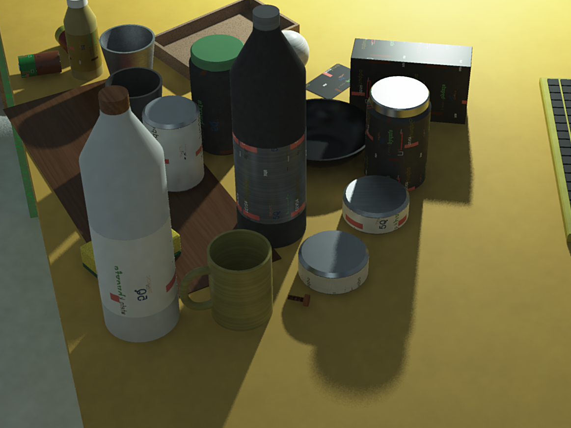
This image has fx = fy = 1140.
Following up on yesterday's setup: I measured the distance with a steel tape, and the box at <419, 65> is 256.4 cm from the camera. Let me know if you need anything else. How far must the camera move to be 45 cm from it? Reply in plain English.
That comes to 211.4 cm.
